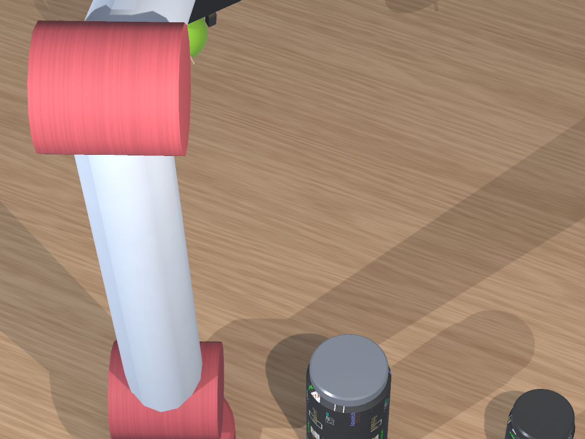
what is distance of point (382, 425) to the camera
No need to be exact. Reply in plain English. Close to 1.7 metres.
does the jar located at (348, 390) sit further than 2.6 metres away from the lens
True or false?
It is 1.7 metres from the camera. false
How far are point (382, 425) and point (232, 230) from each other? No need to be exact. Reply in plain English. It comes to 0.4 metres.
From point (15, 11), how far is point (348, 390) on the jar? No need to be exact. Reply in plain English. 0.9 metres
